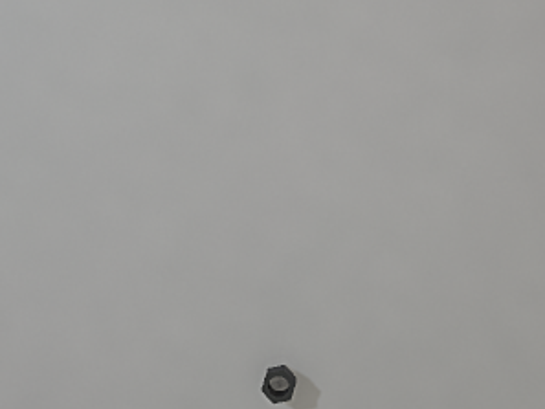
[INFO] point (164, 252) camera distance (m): 0.204
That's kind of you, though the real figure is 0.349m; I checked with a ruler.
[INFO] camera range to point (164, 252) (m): 0.349
